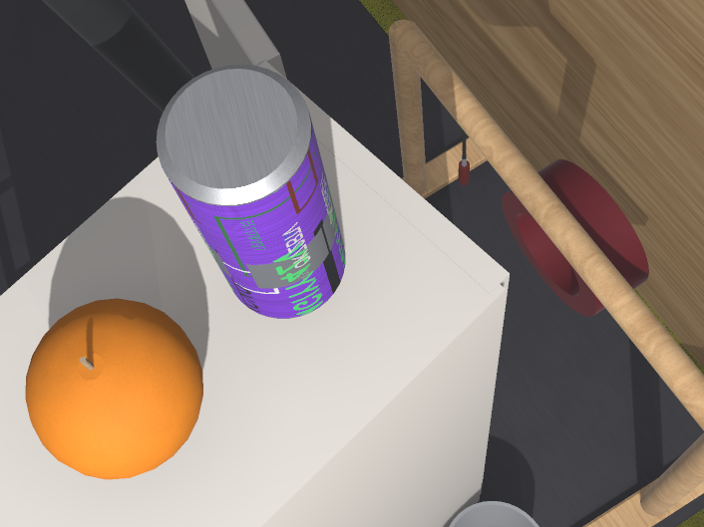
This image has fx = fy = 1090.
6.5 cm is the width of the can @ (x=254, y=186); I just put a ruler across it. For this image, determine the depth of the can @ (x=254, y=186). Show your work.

Physical size = 6.5 cm (from the question)
Opposite edges: (196, 226), (320, 156)
Size in pixels = sqrt((320 - 196)^2 + (226 - 156)^2) = 142 px
Distance = focal length * physical size / size in pixels = 1090 * 6.5 / 142 = 49.9 cm
